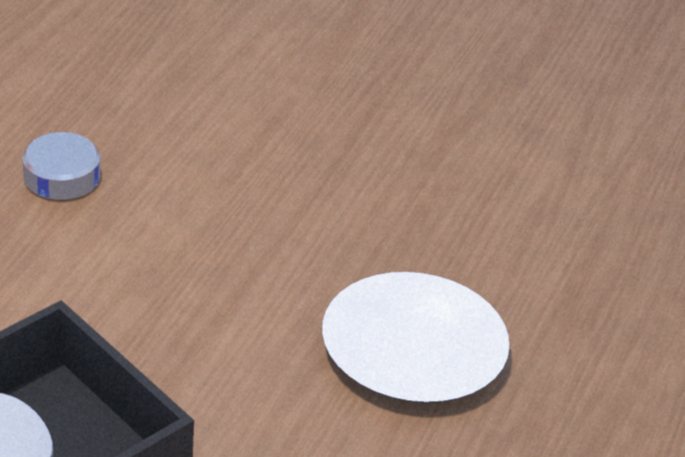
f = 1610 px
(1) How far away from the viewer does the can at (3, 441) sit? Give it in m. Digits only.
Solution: 1.37
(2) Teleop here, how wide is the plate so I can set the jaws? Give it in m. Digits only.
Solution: 0.18
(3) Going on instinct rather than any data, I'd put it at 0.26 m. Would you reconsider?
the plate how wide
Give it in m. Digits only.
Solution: 0.18
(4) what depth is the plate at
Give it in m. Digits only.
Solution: 1.62
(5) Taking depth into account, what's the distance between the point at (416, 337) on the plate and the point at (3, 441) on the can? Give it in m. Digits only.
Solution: 0.47
